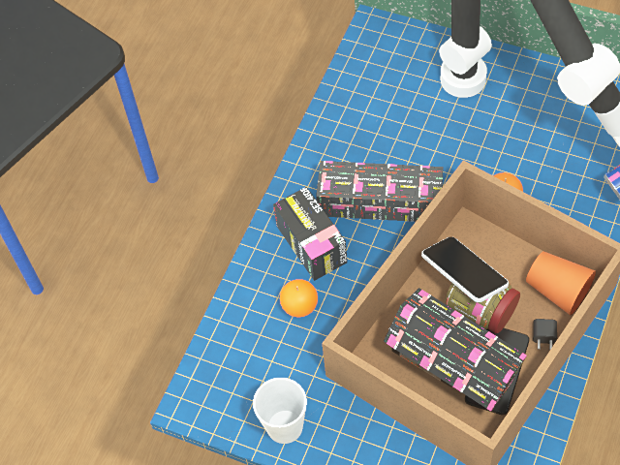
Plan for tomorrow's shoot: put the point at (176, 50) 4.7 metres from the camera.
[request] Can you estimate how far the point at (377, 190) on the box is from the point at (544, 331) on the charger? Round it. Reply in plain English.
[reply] A string stretched from the point at (544, 331) on the charger to the point at (377, 190) on the box would measure 0.4 metres.
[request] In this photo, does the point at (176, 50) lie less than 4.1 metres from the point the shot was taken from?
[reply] Yes
